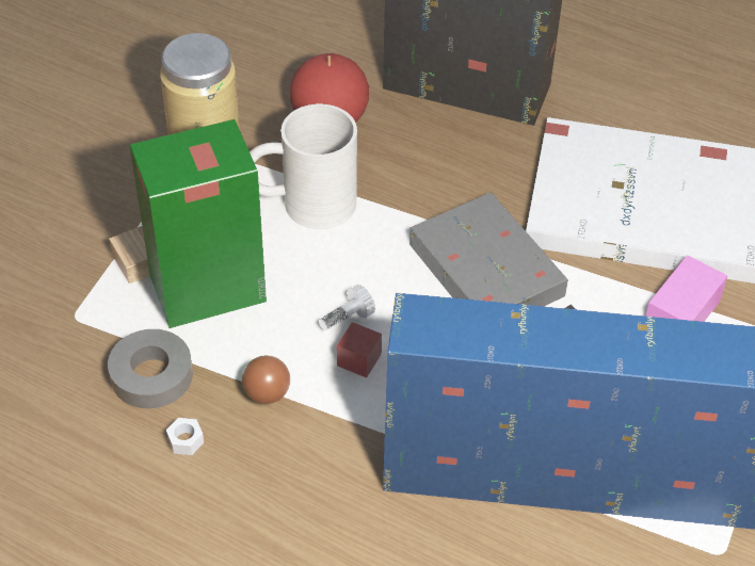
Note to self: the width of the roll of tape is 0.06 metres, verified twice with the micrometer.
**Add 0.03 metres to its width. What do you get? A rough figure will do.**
0.09 metres

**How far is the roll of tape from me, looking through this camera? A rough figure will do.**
about 1.09 metres

